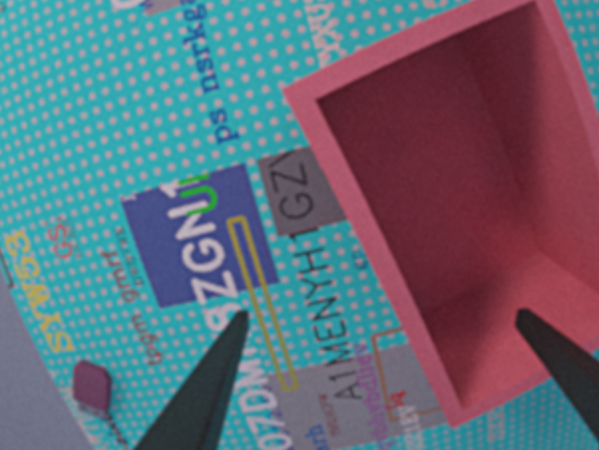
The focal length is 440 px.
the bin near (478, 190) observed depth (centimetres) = 21
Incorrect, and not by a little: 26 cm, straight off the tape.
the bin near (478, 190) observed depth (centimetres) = 26
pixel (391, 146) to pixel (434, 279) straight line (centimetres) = 9
